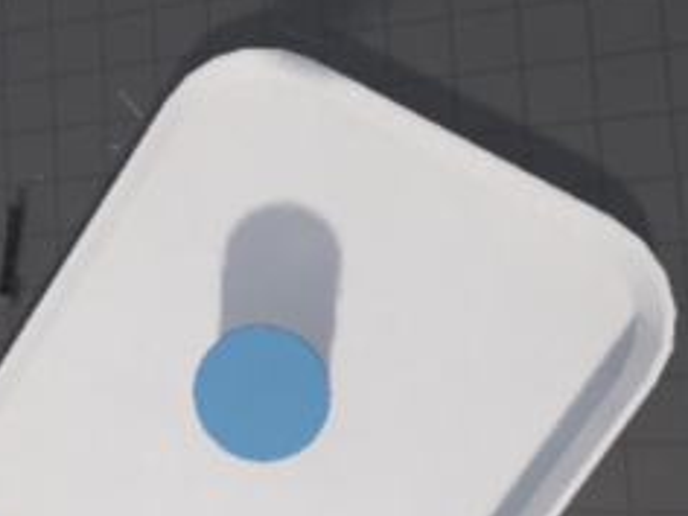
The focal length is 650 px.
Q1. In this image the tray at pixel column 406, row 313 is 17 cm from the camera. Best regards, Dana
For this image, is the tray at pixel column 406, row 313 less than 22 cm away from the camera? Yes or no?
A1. Yes

